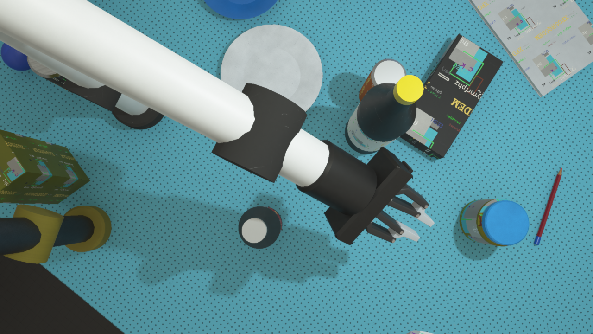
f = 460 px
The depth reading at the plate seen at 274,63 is 817 mm.
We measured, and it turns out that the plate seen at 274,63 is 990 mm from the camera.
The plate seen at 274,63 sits 990 mm from the camera.
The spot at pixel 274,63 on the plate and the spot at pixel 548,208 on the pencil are 648 mm apart.
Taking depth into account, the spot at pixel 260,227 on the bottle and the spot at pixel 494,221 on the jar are 443 mm apart.
